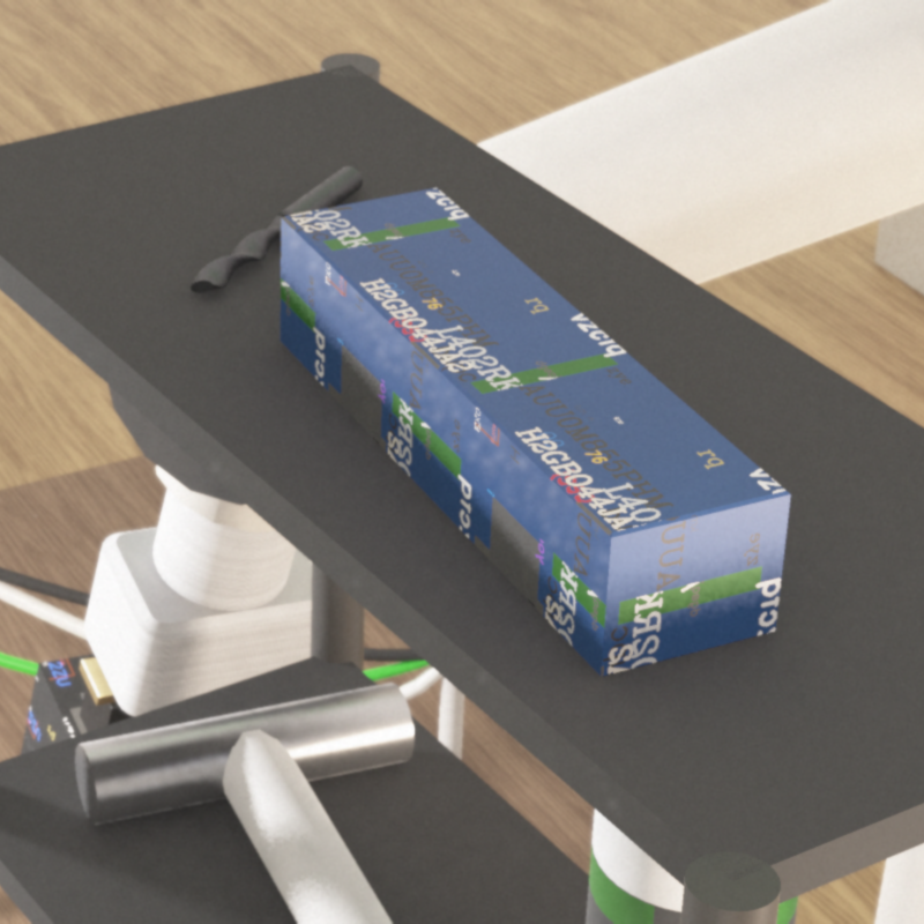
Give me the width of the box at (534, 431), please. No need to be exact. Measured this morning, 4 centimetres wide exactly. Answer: 4 centimetres.
